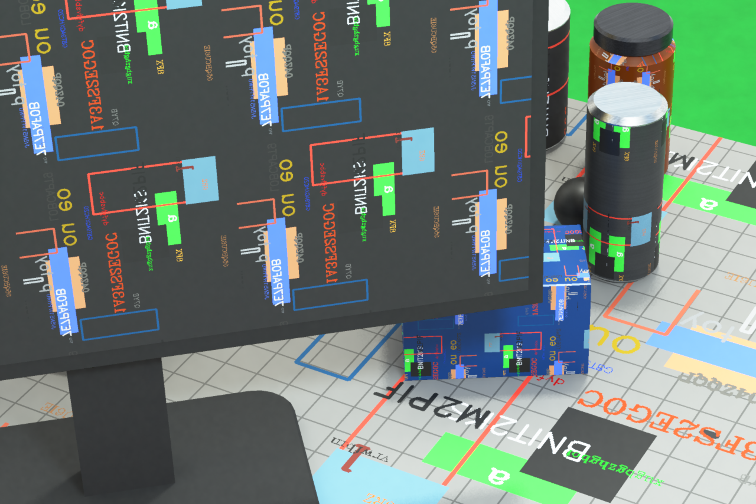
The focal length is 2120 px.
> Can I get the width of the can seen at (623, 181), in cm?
5 cm
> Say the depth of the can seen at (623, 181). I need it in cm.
140 cm
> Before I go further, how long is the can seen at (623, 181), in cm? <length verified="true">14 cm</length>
14 cm
